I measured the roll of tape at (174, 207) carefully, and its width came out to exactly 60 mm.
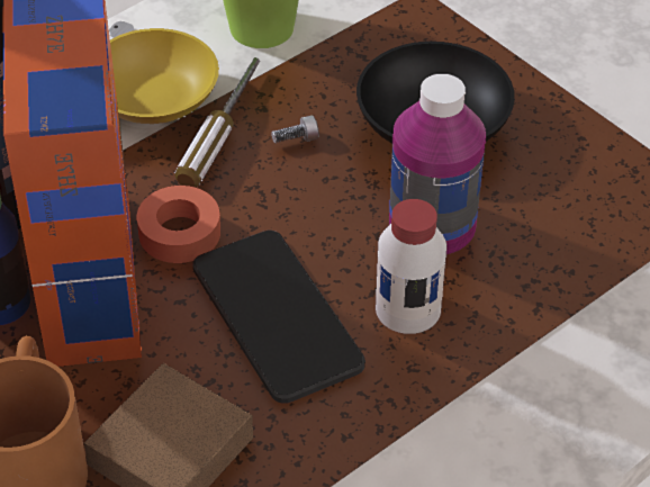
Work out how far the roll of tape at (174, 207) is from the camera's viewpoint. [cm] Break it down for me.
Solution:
Real size ~ 6.0 cm (as stated)
Opposite edges: (137, 224), (219, 224)
Apparent size = 219 - 137 = 82 px
Focal length ~ 1620 px
Distance = focal length * real size / apparent size = 1620 * 6.0 / 82 = 118.5 cm
